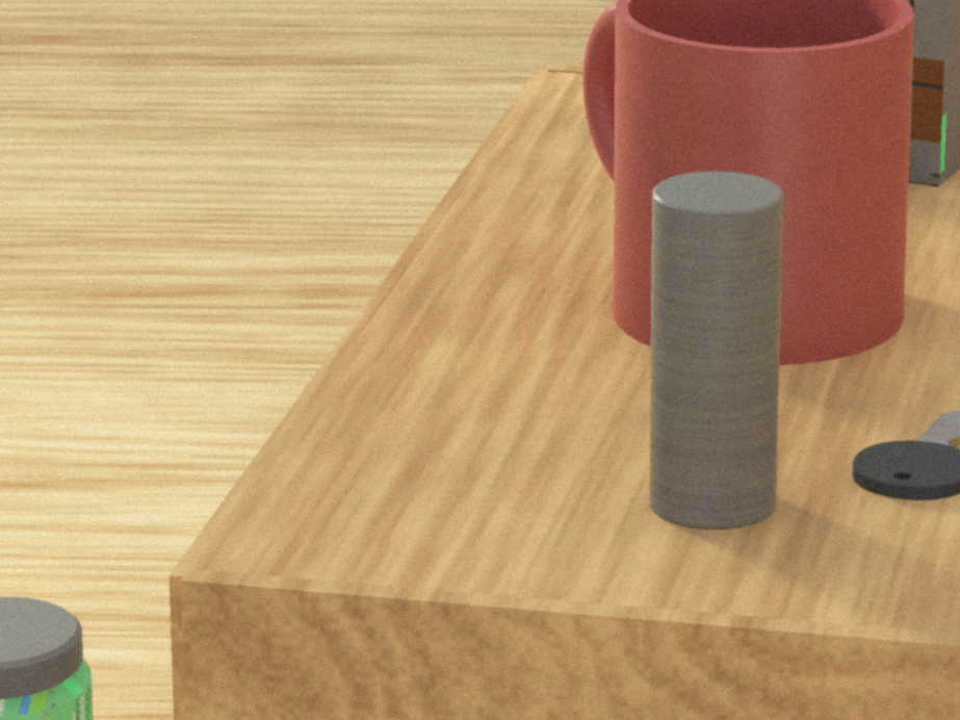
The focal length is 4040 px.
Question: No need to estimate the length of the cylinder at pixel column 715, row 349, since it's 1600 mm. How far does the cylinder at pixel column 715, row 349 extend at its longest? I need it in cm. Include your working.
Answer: 1600 mm can't be right, so I'll go by the picture.
Depth ≈ 85.1 cm
Opposite edges: (713, 529), (718, 172)
Span in the image = sqrt((718 - 713)^2 + (529 - 172)^2) = 357 px
Physical span = depth * span in the image / focal length = 85.1 * 357 / 4040 = 7.5 cm
